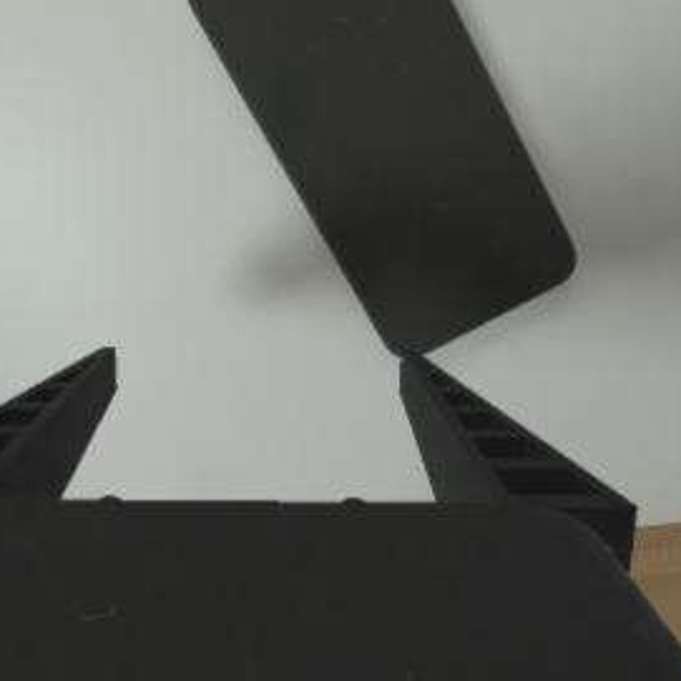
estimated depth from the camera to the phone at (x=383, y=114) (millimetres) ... 161
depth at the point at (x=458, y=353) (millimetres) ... 210
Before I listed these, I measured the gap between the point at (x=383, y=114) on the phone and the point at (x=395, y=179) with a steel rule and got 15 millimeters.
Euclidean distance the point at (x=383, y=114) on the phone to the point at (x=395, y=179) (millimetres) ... 15
